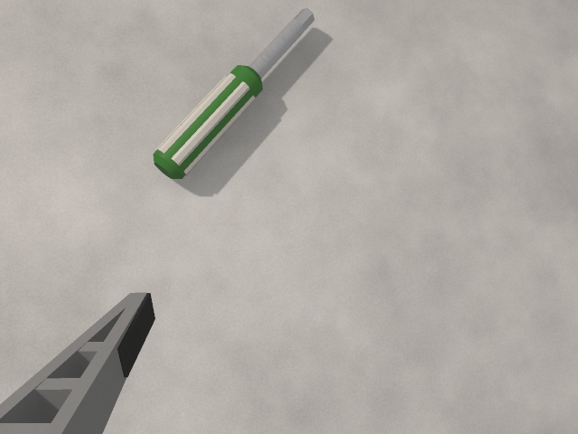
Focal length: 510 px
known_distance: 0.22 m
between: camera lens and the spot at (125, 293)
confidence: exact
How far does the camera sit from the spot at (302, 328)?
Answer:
Approximately 0.227 m
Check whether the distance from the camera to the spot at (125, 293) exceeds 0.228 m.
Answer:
No
